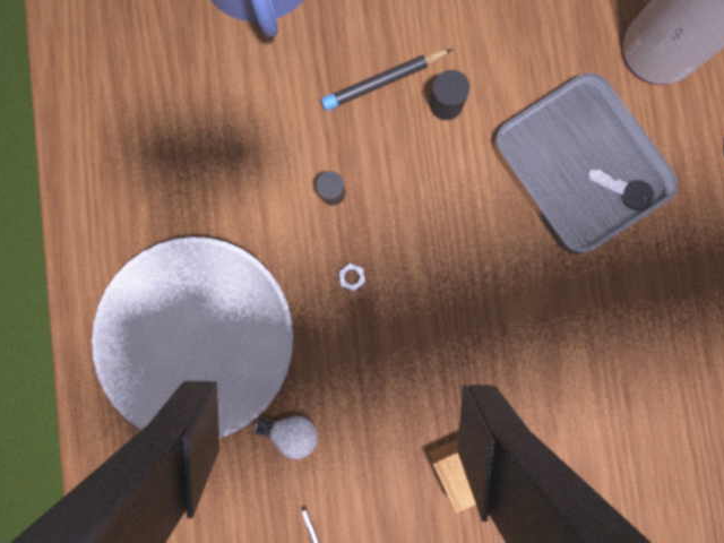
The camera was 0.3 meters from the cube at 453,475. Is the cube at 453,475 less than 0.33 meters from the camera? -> yes
